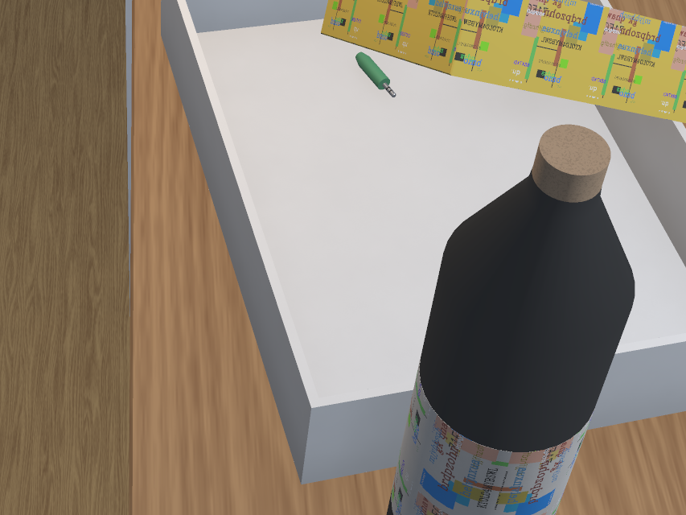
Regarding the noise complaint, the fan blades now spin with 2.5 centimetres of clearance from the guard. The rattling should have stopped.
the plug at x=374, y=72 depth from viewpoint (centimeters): 109.8
